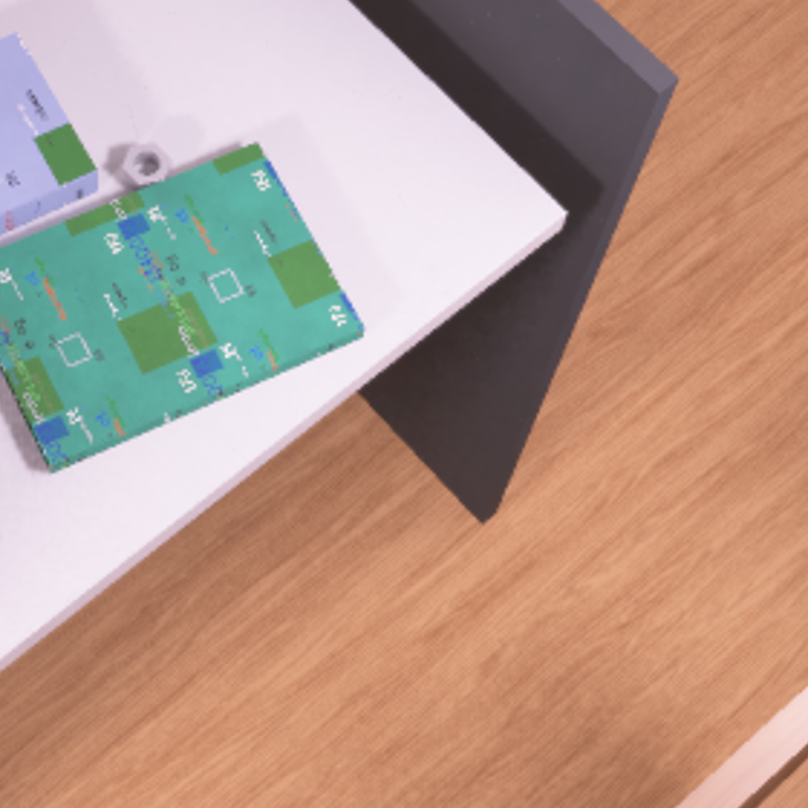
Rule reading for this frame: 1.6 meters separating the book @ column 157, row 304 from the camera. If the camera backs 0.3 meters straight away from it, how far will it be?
1.9 meters.
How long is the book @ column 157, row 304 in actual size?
About 0.24 meters.
